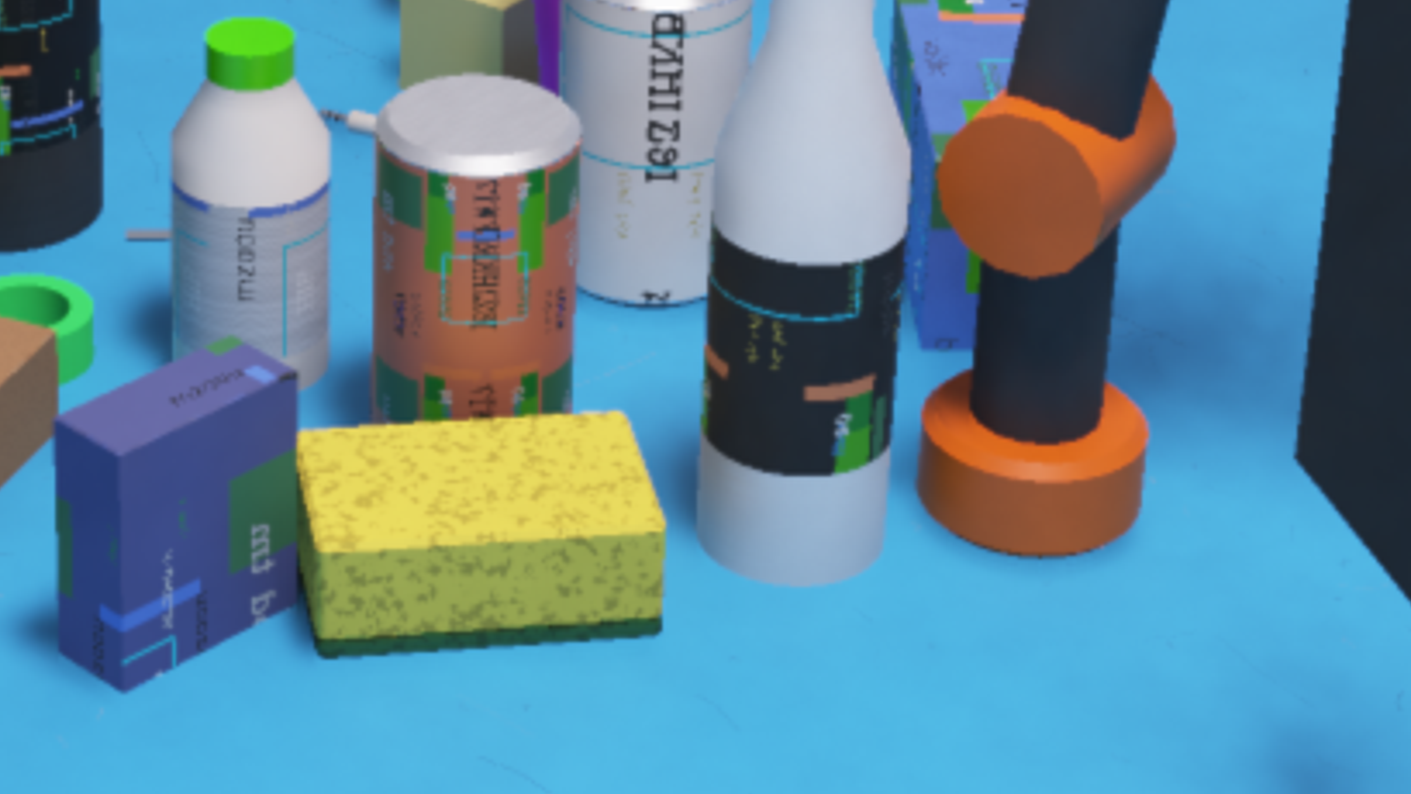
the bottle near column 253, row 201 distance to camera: 1.41 m
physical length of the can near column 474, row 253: 0.11 m
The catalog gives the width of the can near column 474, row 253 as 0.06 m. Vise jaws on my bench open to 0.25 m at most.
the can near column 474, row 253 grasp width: 0.06 m
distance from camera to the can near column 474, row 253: 1.27 m
